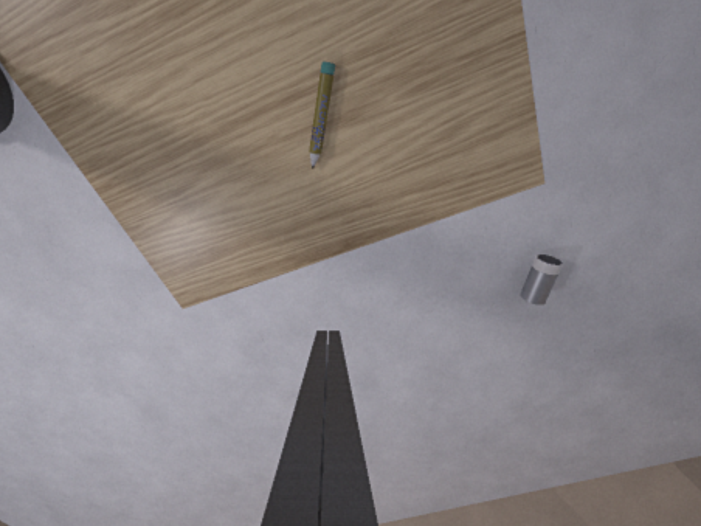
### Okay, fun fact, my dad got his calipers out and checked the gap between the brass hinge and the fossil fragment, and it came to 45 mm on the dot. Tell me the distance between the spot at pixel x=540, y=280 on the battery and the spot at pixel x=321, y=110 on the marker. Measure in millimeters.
Roughly 282 mm

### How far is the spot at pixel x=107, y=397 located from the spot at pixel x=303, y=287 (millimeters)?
Roughly 358 mm

